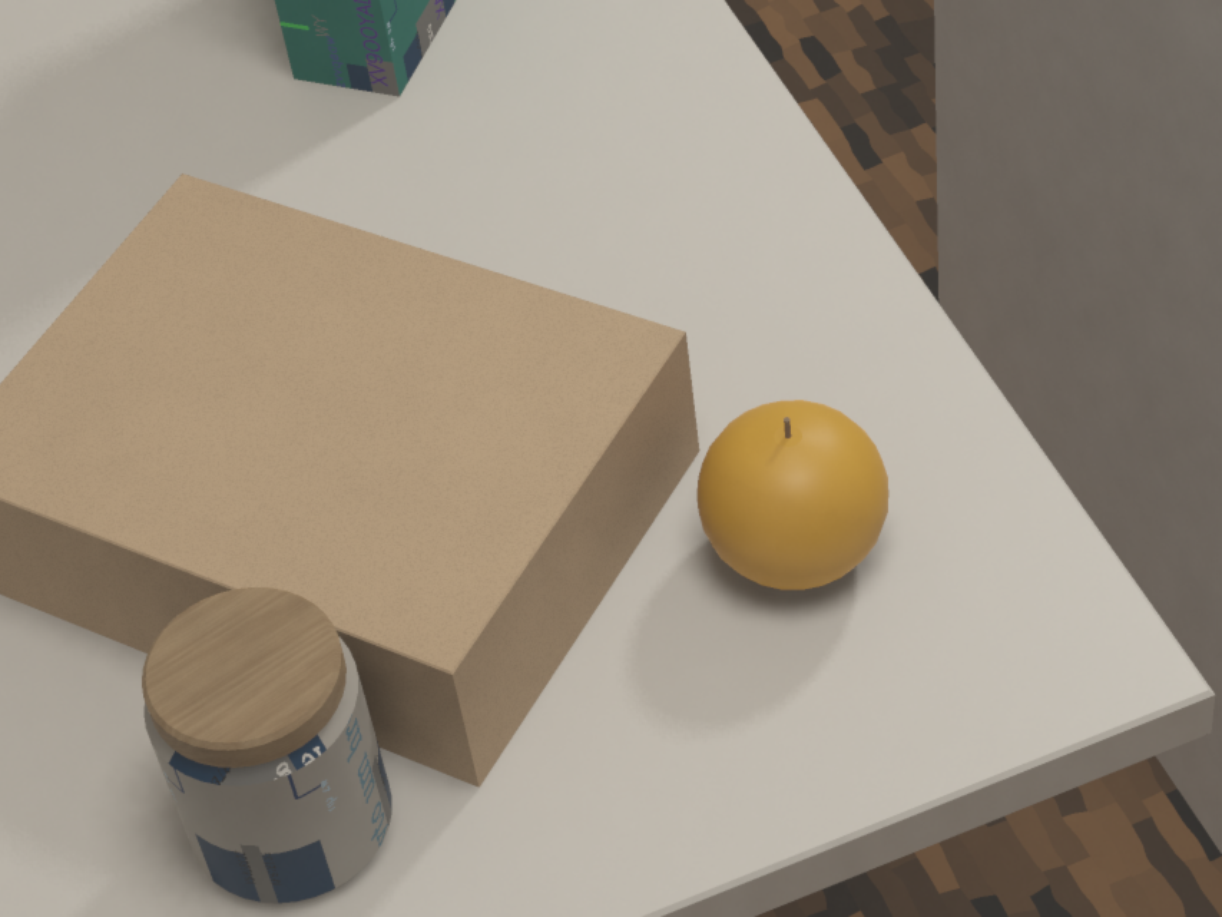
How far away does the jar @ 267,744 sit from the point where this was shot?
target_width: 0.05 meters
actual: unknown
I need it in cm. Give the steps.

Actual size ≈ 8.0 cm
Endpoints: (164, 779), (367, 711)
Size in pixels = sqrt((367 - 164)^2 + (779 - 711)^2) = 214 px
Focal length ≈ 2750 px
Depth = focal length * actual size / size in pixels = 2750 * 8.0 / 214 = 102.8 cm
